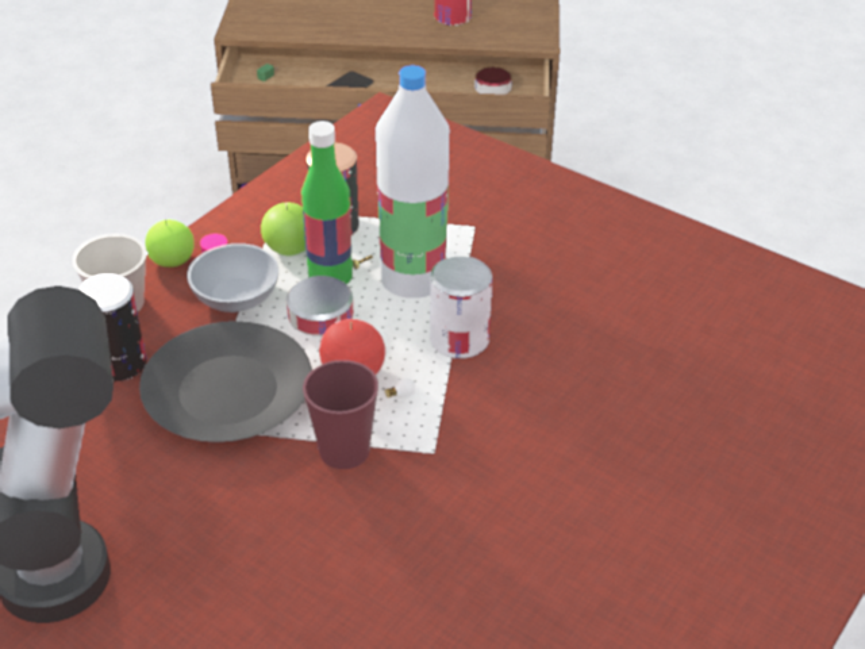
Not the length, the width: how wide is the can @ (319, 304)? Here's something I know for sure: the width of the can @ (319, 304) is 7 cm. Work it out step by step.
True size = 7.0 cm, as given
Answer: 7.0 cm
